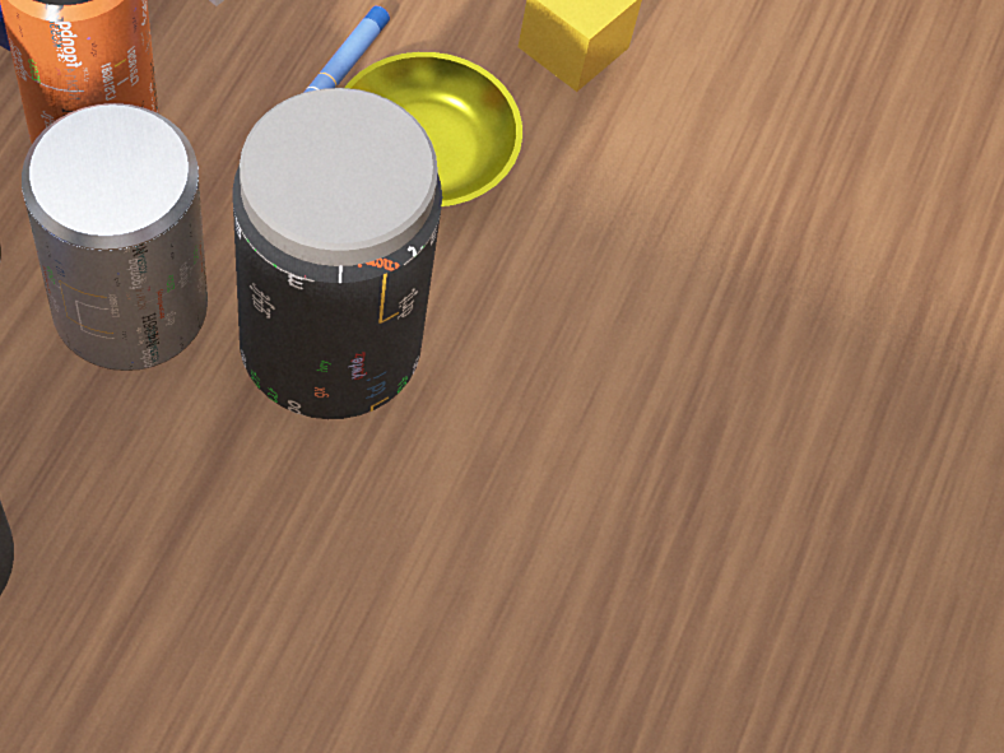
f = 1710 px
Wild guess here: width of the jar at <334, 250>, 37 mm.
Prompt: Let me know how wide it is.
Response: about 80 mm

